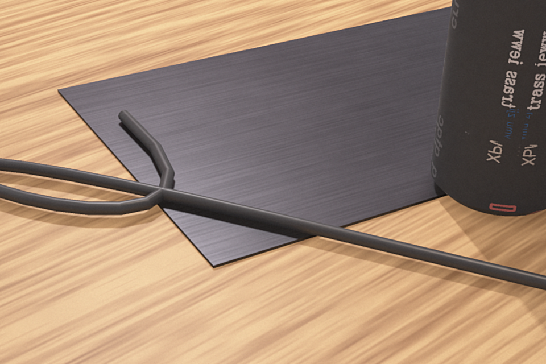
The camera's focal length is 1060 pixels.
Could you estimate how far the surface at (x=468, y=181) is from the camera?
I'd say 21.1in.
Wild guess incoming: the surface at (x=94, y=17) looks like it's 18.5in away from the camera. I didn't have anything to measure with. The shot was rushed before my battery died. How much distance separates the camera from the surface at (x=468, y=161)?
20.9in.
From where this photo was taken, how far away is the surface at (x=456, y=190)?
21.4in or so.
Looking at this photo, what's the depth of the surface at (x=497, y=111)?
Roughly 20in.
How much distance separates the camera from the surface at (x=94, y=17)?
Close to 29.4in.
